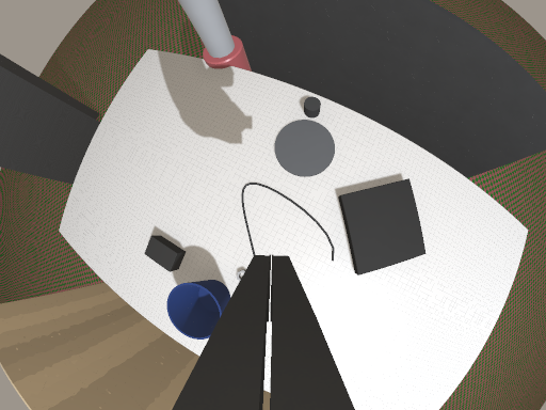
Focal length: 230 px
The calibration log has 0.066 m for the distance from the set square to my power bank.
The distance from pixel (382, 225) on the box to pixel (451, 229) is 0.16 m.
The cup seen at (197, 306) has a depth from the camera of 0.366 m.
